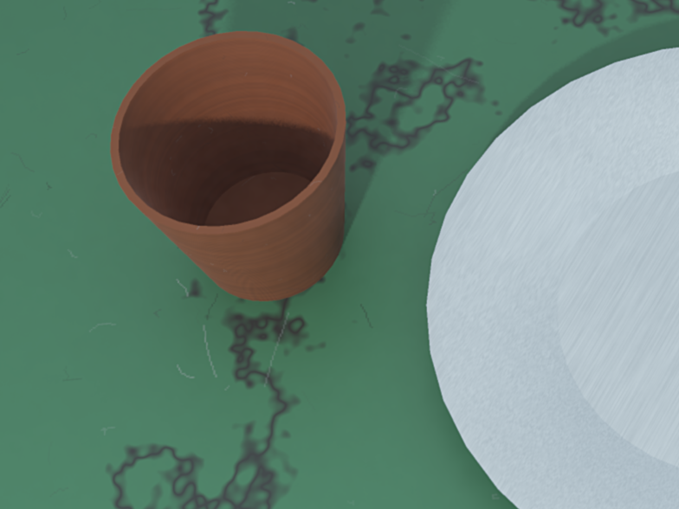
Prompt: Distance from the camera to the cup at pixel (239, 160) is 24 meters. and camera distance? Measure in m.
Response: It looks closer to 0.568 meters, so I'd double-check that 24 meters.

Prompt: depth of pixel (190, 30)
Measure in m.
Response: 0.622 meters.

